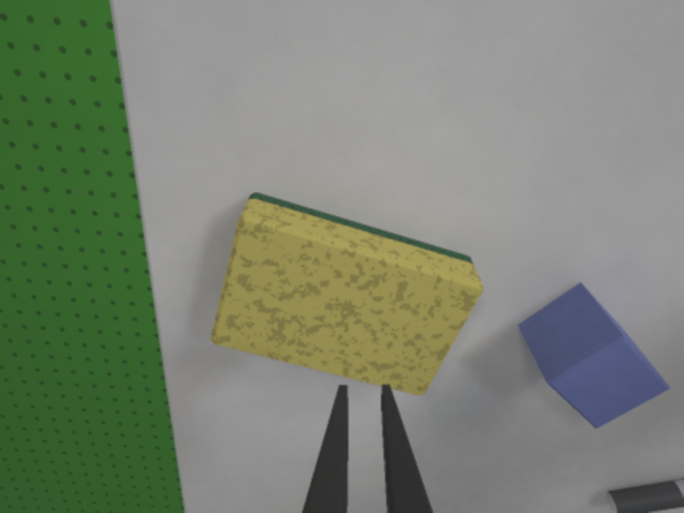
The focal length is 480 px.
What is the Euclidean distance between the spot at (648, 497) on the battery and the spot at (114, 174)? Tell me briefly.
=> They're about 121.8 cm apart.
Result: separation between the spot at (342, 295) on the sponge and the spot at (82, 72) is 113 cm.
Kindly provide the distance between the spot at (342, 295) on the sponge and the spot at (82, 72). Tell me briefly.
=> That's given as 113 cm.
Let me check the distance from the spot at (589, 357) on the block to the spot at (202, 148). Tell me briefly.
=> Straight line: 17.4 cm.
